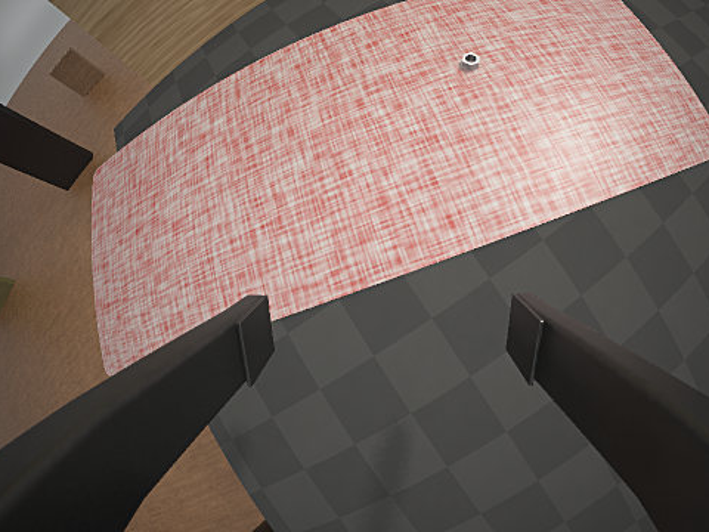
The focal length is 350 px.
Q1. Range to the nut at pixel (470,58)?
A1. 23.5 centimetres

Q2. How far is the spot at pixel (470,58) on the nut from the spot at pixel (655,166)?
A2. 16.6 centimetres

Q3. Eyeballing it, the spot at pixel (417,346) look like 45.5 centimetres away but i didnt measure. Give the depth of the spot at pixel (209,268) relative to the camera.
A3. 26.7 centimetres

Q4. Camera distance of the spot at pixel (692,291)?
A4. 16.6 centimetres

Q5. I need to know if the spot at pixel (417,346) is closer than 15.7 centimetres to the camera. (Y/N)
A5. N

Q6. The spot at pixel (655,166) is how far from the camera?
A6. 18.6 centimetres

